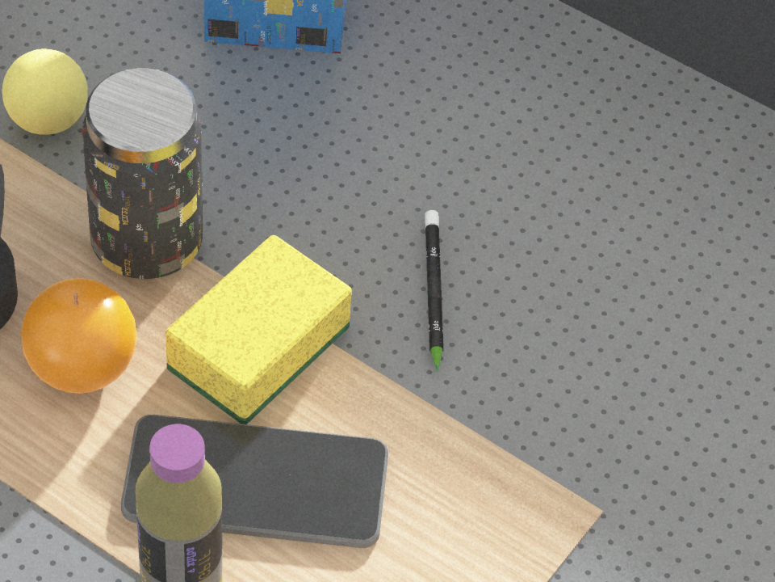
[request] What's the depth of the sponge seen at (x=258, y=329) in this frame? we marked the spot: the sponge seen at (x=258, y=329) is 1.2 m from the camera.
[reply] 1.2 m.
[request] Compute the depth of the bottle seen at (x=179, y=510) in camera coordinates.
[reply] 1.1 m.
